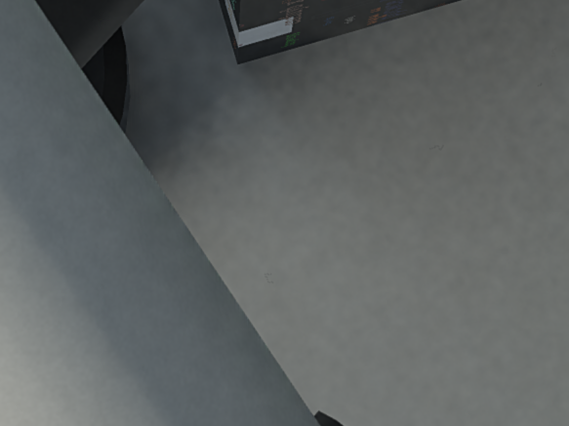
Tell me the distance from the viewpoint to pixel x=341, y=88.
About 0.825 metres from the camera.
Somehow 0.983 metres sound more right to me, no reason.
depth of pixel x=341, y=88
Approximately 0.825 metres.
